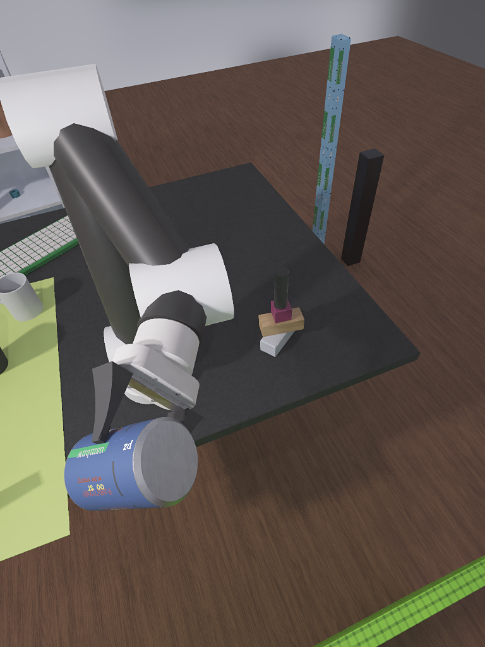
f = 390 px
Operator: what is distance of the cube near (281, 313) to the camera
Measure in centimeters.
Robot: 75.2 centimeters.
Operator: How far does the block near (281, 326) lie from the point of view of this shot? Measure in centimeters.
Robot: 77.6 centimeters.
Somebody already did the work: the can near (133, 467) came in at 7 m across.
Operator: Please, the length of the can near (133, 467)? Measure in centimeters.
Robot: 12.5 centimeters.
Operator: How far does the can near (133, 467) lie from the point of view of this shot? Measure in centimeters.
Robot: 31.3 centimeters.
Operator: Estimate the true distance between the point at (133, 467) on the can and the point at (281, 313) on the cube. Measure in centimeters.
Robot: 48.6 centimeters.
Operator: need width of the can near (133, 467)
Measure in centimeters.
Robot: It looks closer to 7 centimeters, so I'd double-check that 7 m.
